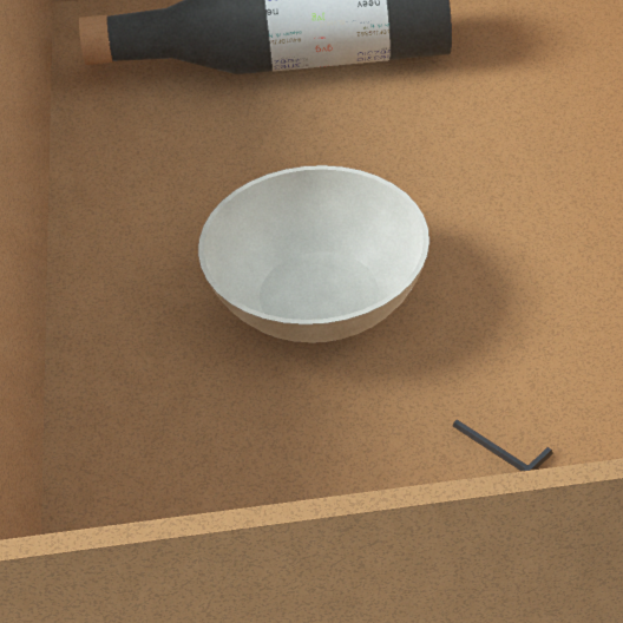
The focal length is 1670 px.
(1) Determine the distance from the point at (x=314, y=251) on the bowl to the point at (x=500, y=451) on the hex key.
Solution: Straight line: 18.1 centimetres.
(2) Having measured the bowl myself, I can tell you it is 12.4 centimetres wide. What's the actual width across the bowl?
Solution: From what you told me, 12.4 centimetres.
